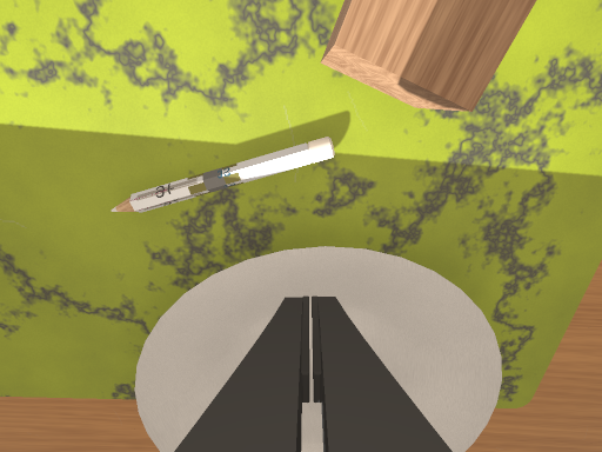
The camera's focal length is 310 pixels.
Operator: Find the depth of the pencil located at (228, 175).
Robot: approximately 5.4 inches
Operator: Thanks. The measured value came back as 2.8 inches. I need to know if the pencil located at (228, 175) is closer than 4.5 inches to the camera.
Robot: yes
